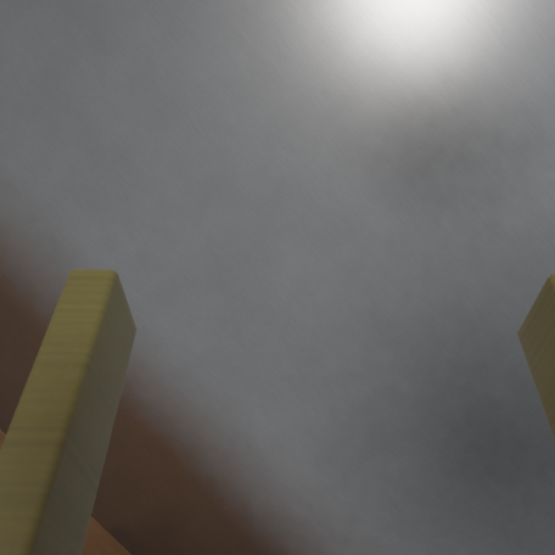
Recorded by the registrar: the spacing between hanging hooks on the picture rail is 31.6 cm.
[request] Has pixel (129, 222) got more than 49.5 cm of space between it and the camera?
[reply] No
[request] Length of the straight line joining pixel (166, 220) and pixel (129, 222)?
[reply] A string stretched from pixel (166, 220) to pixel (129, 222) would measure 3 cm.
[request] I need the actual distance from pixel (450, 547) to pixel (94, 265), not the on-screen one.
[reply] Between pixel (450, 547) and pixel (94, 265), the distance is 35.8 cm.
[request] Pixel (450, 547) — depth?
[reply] The camera sees pixel (450, 547) at a depth of 42.8 cm.
